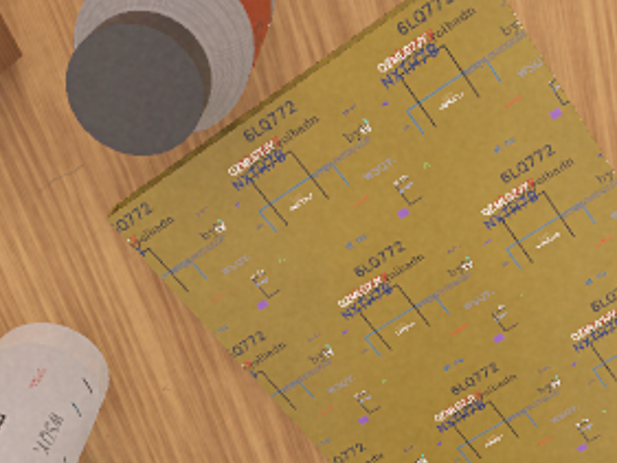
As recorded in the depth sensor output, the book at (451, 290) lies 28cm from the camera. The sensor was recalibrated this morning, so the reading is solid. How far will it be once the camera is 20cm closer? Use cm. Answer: That would be 8cm.
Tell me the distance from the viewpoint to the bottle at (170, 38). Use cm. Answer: The depth is 17.9cm.
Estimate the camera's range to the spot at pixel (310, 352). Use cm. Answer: 29.1cm from the camera.
